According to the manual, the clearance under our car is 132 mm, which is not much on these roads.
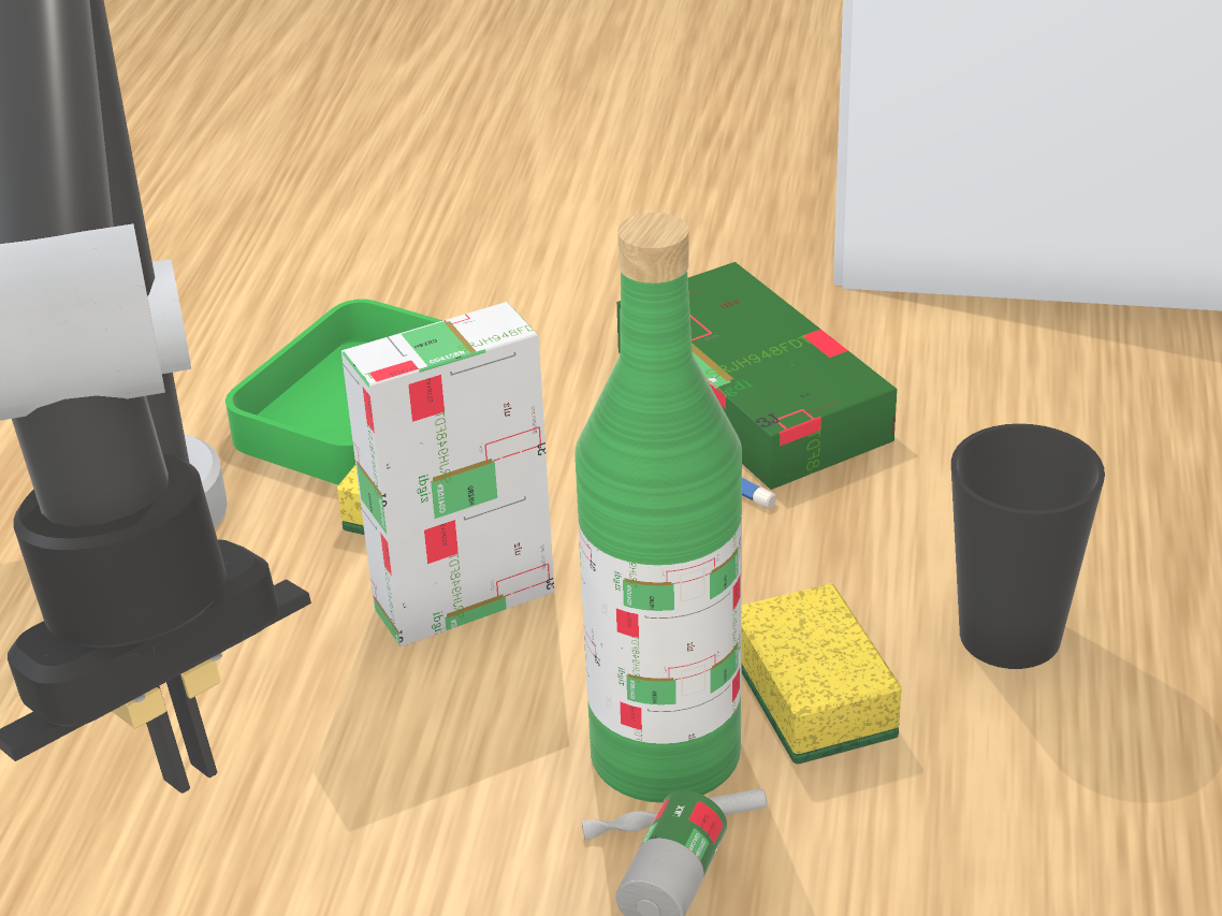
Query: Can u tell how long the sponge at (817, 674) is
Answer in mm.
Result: 92 mm
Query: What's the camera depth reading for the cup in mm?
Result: 1059 mm
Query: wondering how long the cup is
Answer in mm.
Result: 128 mm
